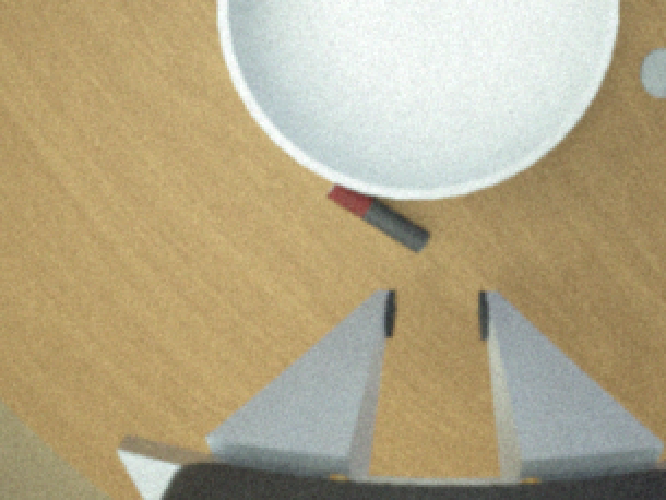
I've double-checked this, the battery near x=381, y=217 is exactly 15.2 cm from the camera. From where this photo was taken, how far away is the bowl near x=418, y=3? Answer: approximately 12.7 cm
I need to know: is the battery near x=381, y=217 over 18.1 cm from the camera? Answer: no
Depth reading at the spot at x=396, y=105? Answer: approximately 13.7 cm
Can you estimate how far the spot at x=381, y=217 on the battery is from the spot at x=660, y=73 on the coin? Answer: approximately 10.2 cm
